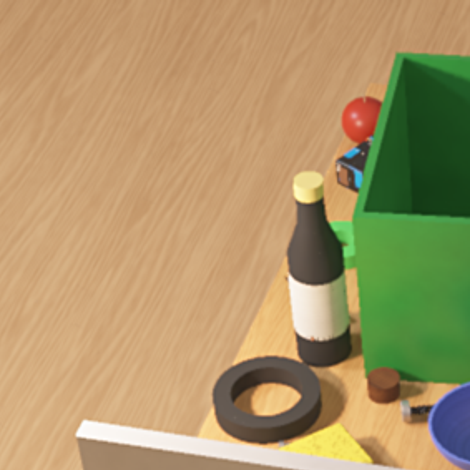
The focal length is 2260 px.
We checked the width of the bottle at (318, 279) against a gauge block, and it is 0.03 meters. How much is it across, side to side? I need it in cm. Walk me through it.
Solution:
True size ≈ 3.0 cm, as given
Answer: 3.0 cm
